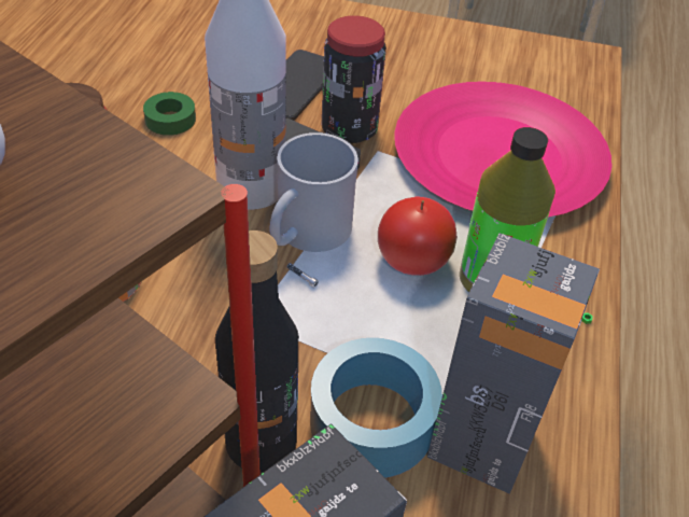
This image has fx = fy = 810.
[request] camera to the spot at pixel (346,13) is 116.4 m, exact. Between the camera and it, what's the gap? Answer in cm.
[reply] It looks closer to 116.4 cm, so I'd double-check that 116.4 m.
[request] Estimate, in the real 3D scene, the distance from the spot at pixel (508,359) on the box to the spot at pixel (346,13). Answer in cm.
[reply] 75.3 cm
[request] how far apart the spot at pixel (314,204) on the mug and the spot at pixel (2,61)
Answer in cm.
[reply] 38.8 cm
